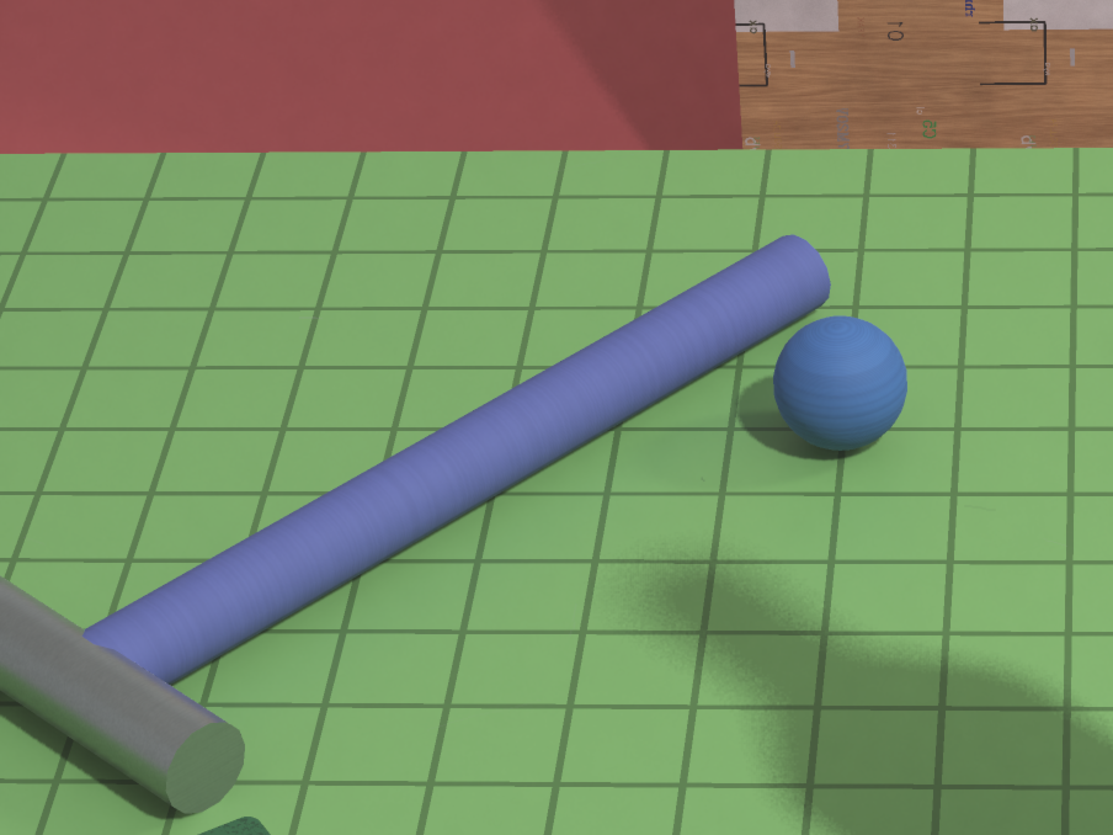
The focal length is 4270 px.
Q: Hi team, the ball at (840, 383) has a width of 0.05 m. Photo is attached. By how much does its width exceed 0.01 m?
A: That would be 0.04 m.
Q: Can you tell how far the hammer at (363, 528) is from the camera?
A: The camera sees the hammer at (363, 528) at a depth of 1.55 m.
